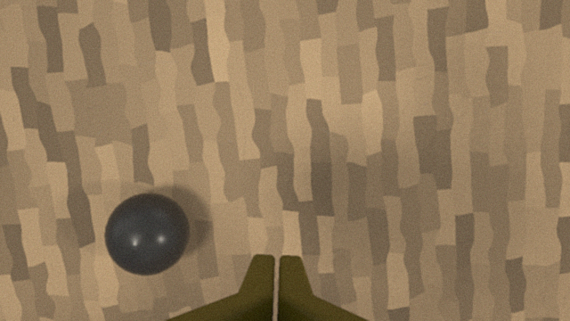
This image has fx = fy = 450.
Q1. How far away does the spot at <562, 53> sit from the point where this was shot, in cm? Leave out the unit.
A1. 22.4

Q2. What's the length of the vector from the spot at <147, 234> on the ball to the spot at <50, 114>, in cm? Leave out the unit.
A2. 8.7

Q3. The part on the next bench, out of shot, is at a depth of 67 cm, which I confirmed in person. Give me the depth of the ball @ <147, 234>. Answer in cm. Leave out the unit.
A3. 19.9

